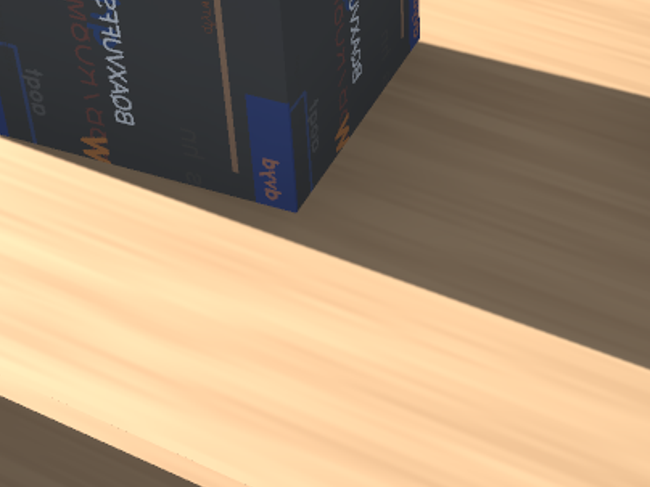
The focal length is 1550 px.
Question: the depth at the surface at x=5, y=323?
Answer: 12.3 inches

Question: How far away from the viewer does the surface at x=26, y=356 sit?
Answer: 12 inches

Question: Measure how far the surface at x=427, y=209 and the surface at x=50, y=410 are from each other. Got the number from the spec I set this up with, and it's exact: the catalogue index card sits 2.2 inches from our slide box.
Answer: 3.5 inches

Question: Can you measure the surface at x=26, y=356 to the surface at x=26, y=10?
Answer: 2.9 inches

